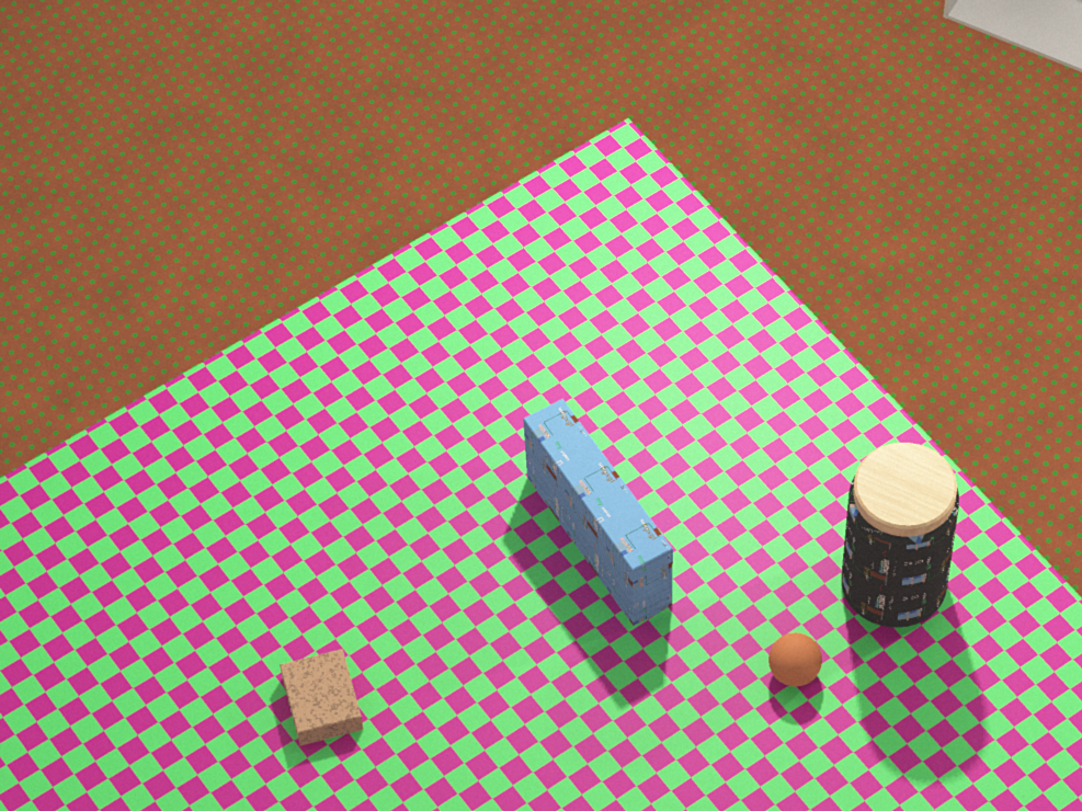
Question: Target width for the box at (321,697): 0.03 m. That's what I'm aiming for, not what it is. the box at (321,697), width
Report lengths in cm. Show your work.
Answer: Distance from the camera ≈ 247.1 cm
Edge pixels: (289, 705), (353, 689)
Size in pixels = √((353 - 289)² + (705 - 689)²) = 66 px
Focal length ≈ 3130 px
Real size = distance from the camera × size in pixels / focal length = 247.1 × 66 / 3130 = 5.2 cm
